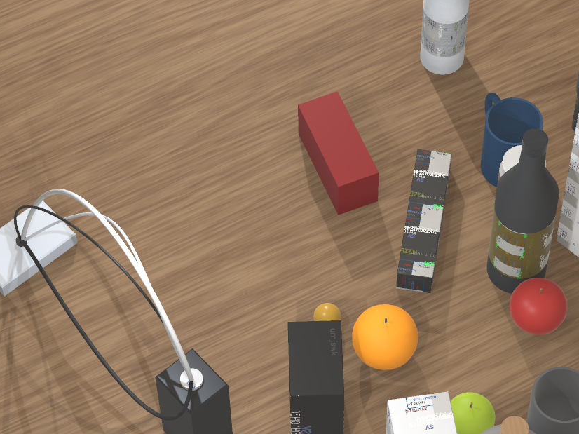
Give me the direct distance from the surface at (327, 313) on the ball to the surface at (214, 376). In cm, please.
23 centimetres
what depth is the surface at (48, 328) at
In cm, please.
273 centimetres
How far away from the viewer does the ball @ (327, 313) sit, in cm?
270 centimetres
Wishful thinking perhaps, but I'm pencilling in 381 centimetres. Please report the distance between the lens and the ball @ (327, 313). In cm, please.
270 centimetres
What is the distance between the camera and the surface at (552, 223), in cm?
263 centimetres
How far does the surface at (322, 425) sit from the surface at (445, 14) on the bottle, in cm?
59 centimetres
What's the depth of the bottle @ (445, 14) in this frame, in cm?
281 centimetres
